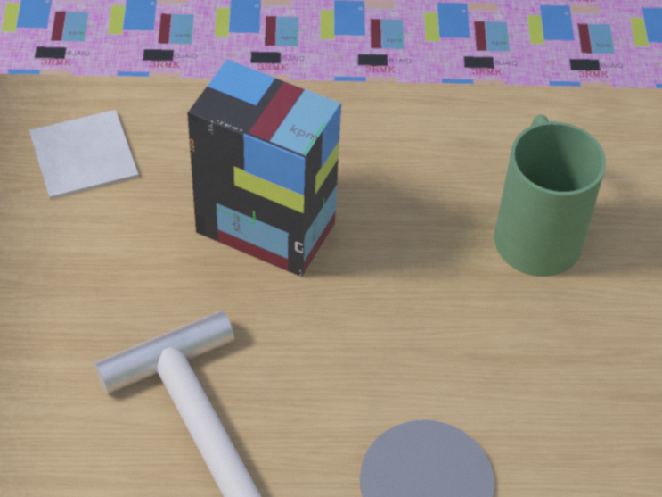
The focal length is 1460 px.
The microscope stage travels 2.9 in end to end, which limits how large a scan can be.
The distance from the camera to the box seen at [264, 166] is 44.8 in.
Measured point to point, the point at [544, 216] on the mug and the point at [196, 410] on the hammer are 12.5 in apart.
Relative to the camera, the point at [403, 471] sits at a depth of 44.2 in.
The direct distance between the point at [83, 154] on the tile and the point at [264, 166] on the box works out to 9.2 in.
